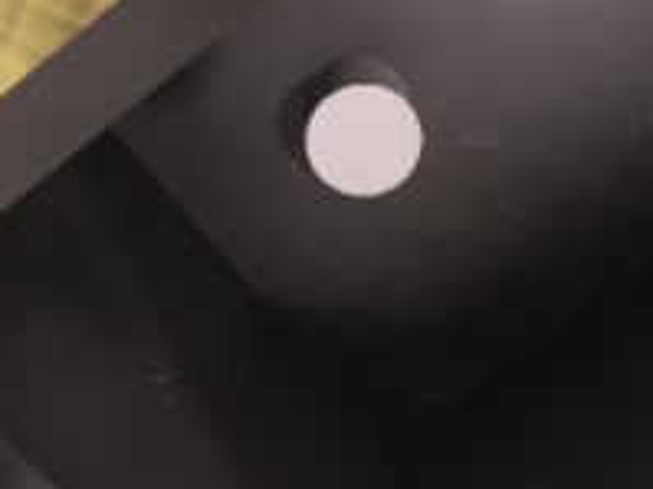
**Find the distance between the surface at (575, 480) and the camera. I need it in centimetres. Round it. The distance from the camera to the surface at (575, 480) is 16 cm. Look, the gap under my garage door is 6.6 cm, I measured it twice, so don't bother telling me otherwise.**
16 cm

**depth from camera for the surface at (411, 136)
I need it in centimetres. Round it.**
about 16 cm

